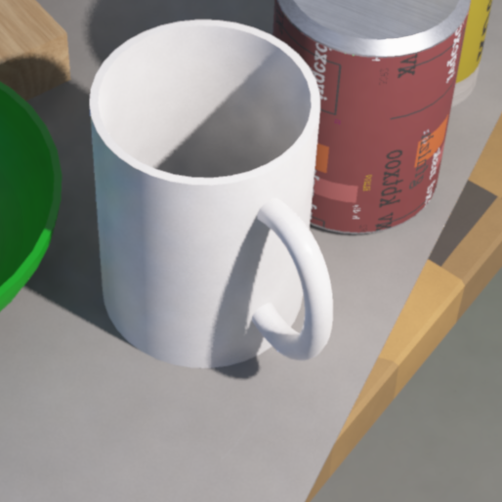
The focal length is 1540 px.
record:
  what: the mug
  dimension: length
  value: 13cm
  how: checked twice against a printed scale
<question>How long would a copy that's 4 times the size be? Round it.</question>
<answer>52cm.</answer>
